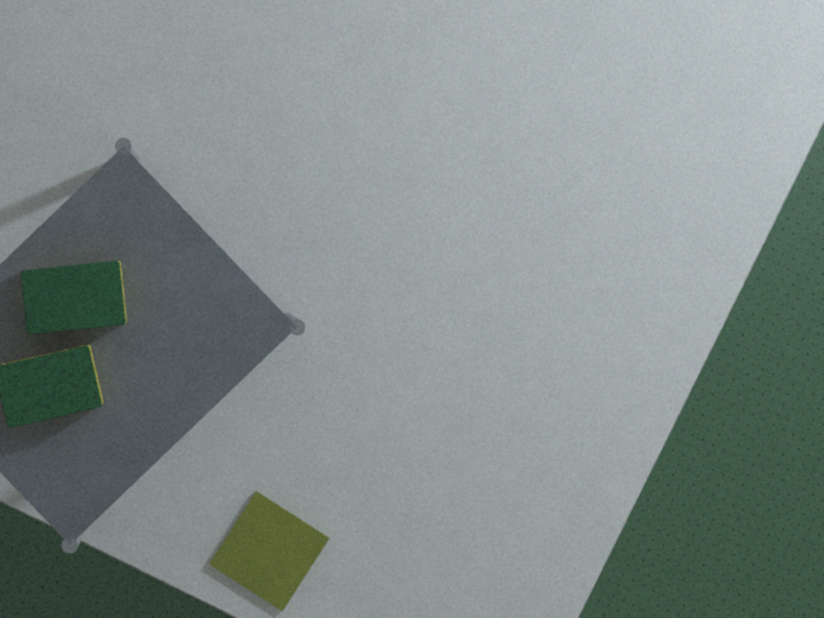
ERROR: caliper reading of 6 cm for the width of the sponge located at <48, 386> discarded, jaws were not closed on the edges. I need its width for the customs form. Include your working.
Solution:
Depth ≈ 232.6 cm
Endpoints: (41, 355), (55, 417)
Size in the image = √((55 - 41)² + (417 - 355)²) = 64 px
Focal length ≈ 2220 px
True size = depth × size in the image / focal length = 232.6 × 64 / 2220 = 6.7 cm
